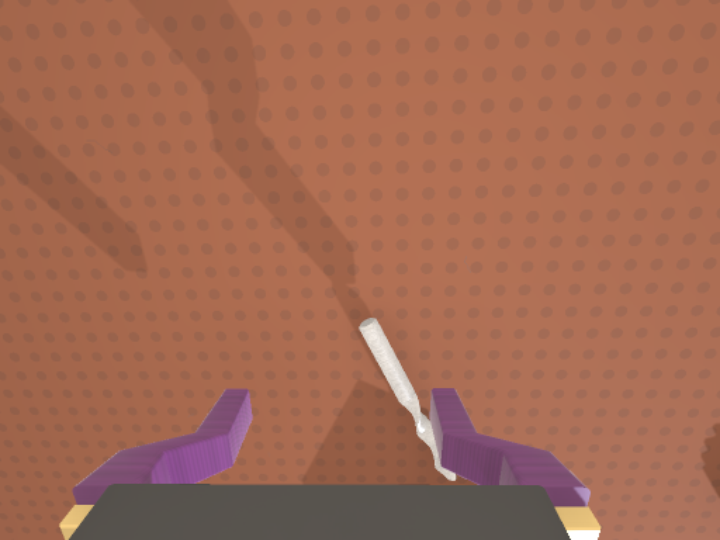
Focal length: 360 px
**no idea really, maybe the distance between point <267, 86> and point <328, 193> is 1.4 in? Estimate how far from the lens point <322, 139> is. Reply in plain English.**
The depth of point <322, 139> is 5.1 in.

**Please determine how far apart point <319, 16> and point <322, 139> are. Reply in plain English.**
The 3D distance between point <319, 16> and point <322, 139> comes to 1.5 in.

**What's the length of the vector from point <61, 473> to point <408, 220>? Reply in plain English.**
The segment joining point <61, 473> and point <408, 220> has a length of 8.3 in.

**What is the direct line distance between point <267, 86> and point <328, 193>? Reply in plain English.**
The direct distance between point <267, 86> and point <328, 193> works out to 1.6 in.

